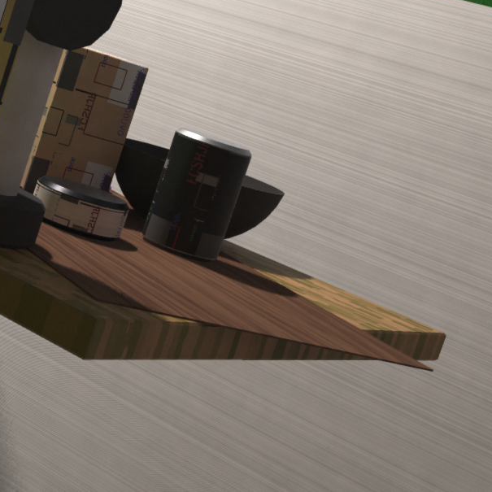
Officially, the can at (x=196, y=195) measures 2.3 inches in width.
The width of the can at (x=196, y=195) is 2.3 inches.
